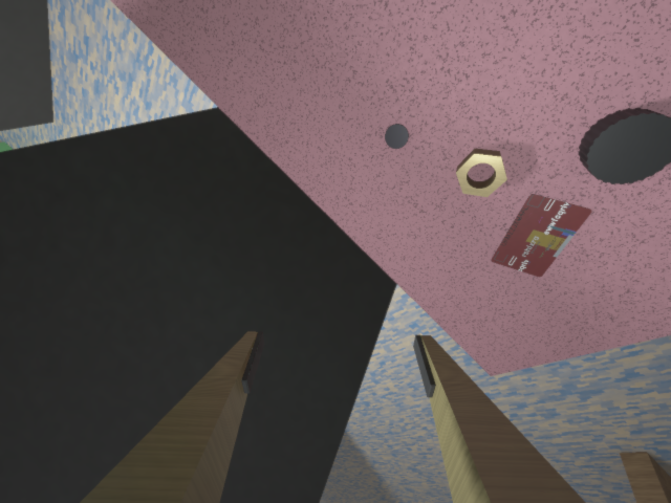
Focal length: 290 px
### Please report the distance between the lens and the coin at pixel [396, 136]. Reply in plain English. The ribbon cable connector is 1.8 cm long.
The coin at pixel [396, 136] is at a depth of 29.4 cm.

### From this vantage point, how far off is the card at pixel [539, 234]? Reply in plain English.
The z-distance from the camera to the card at pixel [539, 234] is 29.3 cm.

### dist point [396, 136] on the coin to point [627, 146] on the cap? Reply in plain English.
The 3D distance between point [396, 136] on the coin and point [627, 146] on the cap comes to 17.9 cm.

